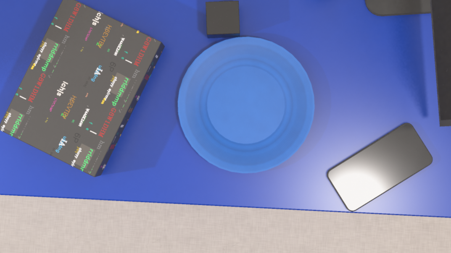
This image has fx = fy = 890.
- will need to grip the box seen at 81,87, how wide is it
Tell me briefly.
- Approximately 0.17 m.
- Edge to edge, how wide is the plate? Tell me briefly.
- My estimate is 0.21 m.
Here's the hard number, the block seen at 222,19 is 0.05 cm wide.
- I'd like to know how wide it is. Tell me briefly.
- 0.05 cm can't be right. It looks like about 0.05 m.
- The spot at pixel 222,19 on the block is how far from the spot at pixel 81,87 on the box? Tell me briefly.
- About 0.24 m.
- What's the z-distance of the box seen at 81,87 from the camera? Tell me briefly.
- About 1.33 m from the camera.
